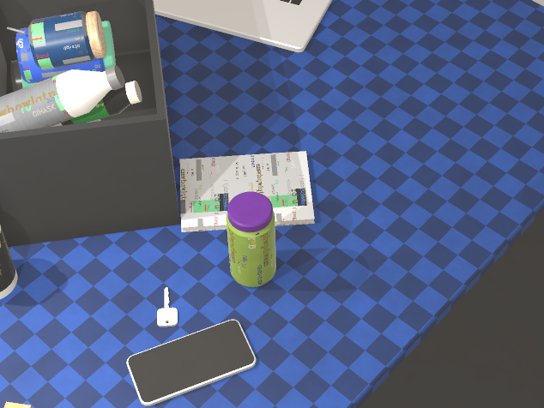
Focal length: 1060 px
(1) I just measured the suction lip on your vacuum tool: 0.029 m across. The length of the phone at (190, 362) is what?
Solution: About 0.15 m, I think.
